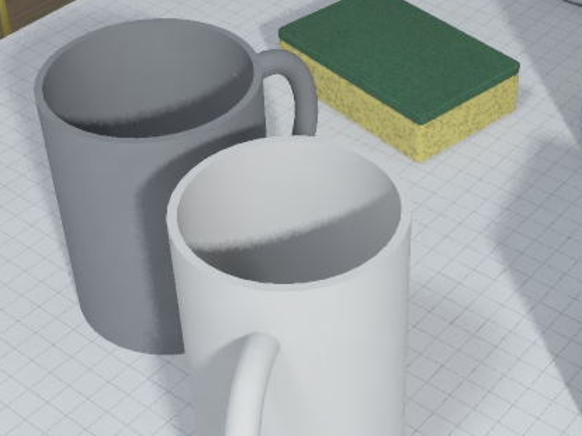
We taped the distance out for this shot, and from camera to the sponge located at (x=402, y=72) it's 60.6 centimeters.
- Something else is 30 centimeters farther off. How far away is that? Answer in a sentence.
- That comes to 90.6 centimeters.
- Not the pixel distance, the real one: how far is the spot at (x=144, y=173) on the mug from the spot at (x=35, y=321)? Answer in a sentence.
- I get 11.7 centimeters.
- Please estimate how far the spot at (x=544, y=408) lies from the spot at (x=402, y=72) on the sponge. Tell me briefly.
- 20.9 centimeters
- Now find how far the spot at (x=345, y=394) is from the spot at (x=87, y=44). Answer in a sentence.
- It comes to 19.5 centimeters.
